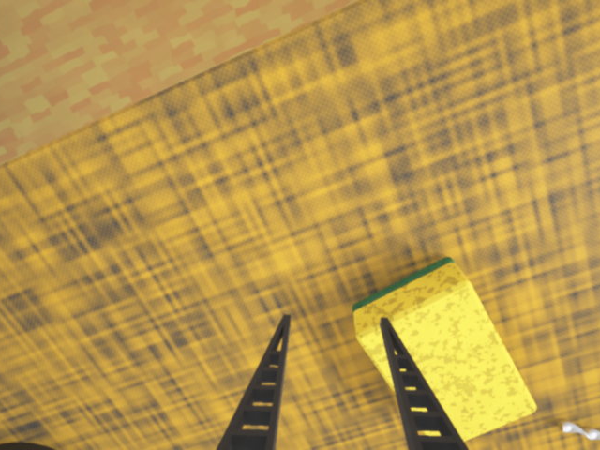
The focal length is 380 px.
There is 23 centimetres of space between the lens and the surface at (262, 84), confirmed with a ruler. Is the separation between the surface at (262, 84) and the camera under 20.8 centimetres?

no

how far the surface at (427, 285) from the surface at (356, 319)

5.3 centimetres

